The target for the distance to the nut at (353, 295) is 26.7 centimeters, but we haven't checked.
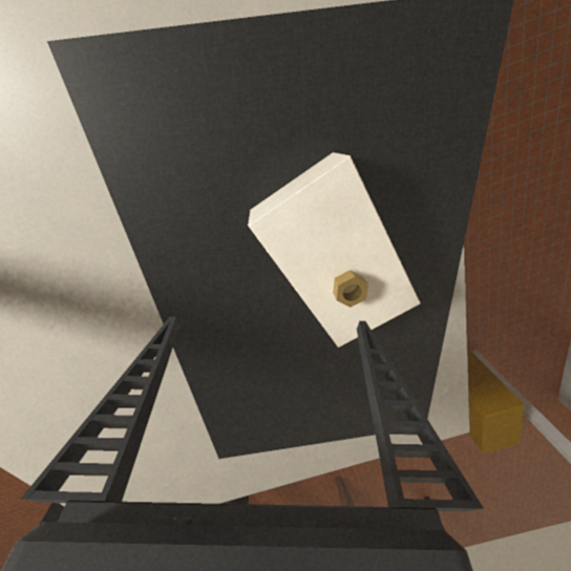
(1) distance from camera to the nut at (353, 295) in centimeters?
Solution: 29.4
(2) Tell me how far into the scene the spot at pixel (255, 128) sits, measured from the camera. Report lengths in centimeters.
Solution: 27.6
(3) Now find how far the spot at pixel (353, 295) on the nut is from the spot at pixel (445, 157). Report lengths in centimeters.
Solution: 18.9
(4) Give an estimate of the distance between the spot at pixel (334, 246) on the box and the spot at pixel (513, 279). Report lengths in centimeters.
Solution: 161.8
